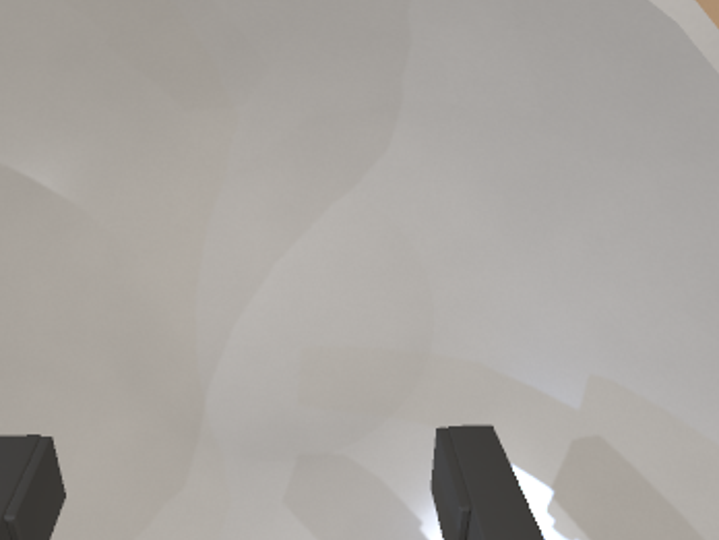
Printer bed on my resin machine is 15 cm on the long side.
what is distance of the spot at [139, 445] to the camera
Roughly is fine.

about 17 cm

